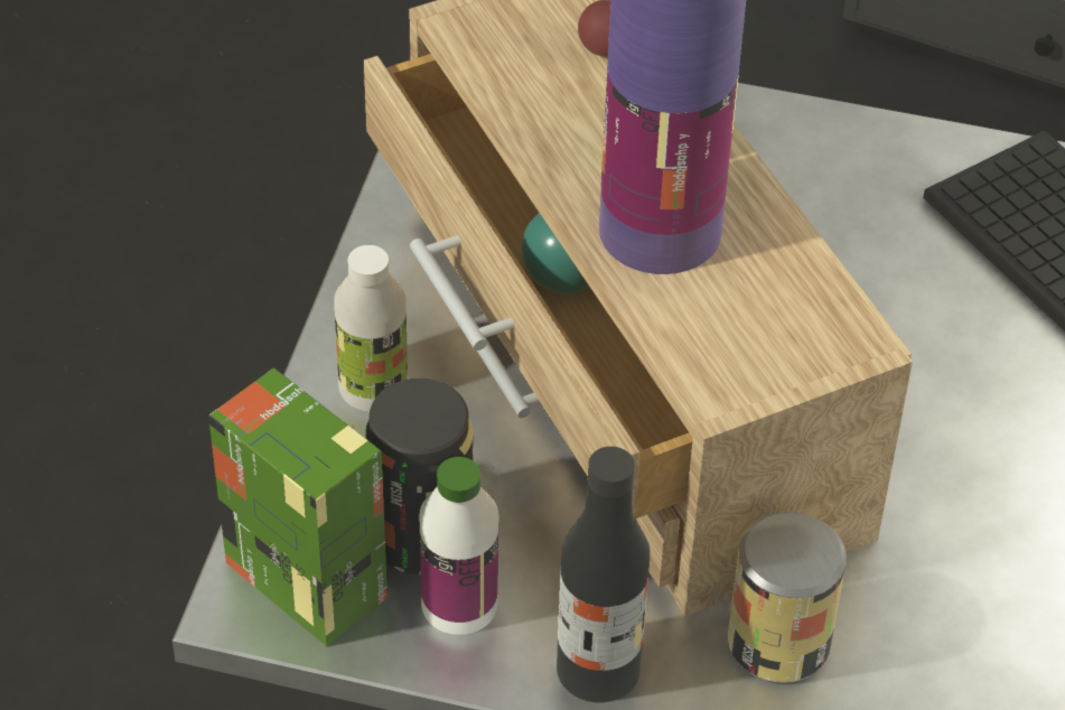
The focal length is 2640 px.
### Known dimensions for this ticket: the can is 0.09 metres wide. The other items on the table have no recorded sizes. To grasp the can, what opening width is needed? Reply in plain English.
From what you told me, 0.09 metres.

